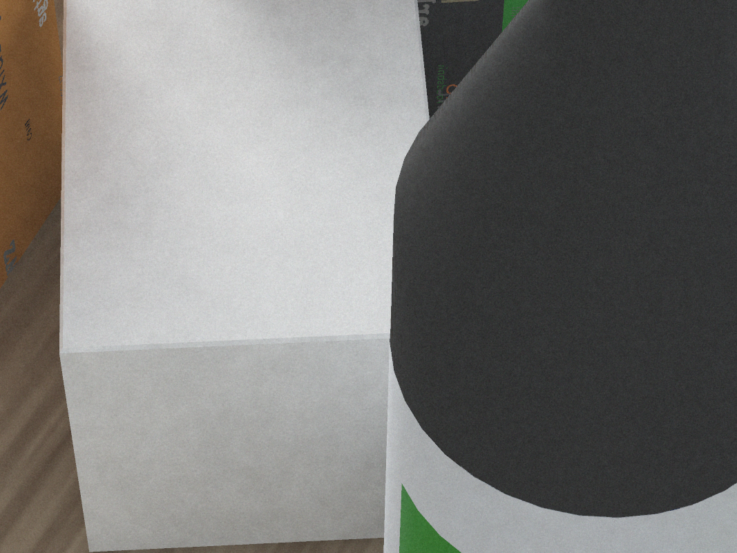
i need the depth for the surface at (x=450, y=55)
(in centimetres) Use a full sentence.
The camera sees the surface at (x=450, y=55) at a depth of 66.5 centimetres.
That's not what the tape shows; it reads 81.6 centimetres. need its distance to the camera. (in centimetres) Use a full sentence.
Seen from the camera, the surface at (x=450, y=55) lies at a depth of 81.6 centimetres.
